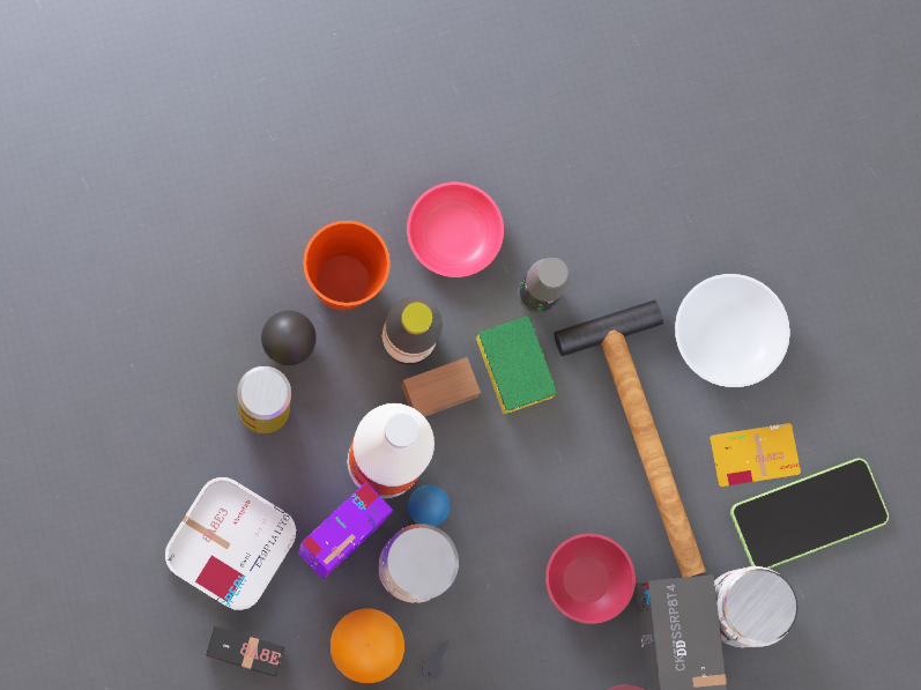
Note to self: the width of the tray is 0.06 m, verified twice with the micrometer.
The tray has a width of 0.06 m.
